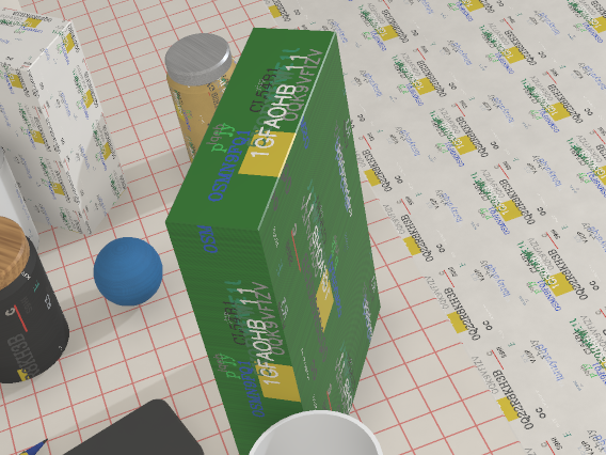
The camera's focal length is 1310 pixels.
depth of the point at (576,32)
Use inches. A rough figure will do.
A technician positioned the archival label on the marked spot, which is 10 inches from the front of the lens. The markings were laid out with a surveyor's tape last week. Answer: Its depth is about 100 inches.
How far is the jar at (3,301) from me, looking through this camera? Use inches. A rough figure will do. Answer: Depth: 39 inches.
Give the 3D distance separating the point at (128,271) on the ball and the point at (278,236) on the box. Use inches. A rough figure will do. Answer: Around 12 inches, point to point.
